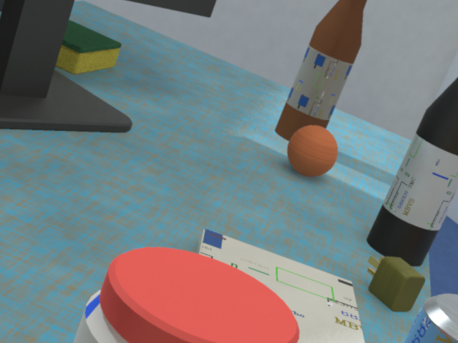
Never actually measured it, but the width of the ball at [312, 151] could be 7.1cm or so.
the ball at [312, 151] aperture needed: 5.5cm
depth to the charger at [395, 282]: 72.6cm
